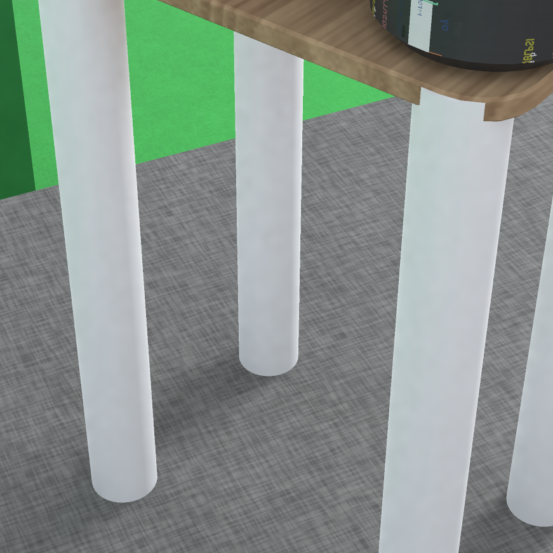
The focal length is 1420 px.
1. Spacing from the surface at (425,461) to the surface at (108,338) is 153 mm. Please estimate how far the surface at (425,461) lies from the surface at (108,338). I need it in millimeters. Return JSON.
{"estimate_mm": 153}
